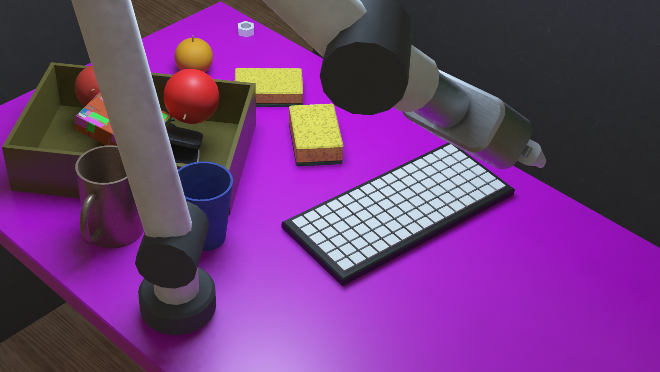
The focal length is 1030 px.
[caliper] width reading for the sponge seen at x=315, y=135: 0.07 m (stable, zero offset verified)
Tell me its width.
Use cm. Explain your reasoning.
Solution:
Real size ≈ 7.0 cm (as stated)
No estimate is needed, so the answer is 7.0 cm.
